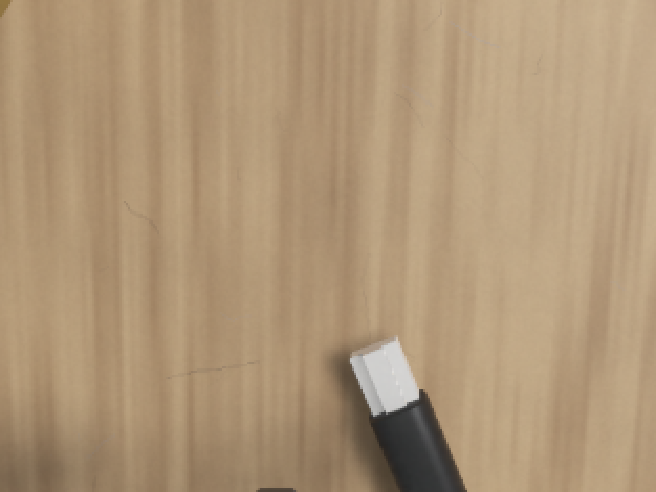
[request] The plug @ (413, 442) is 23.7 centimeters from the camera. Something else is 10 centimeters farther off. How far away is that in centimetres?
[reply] That comes to 33.7 centimeters.
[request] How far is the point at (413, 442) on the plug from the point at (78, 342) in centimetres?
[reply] 8.5 centimeters
